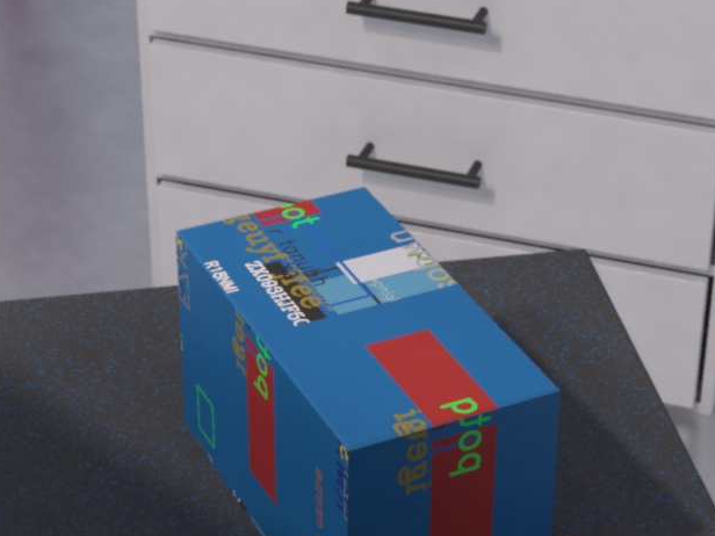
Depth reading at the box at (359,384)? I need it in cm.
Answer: roughly 61.2 cm
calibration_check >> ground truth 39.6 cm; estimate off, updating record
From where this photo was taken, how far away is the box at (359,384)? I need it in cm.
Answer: 39.6 cm
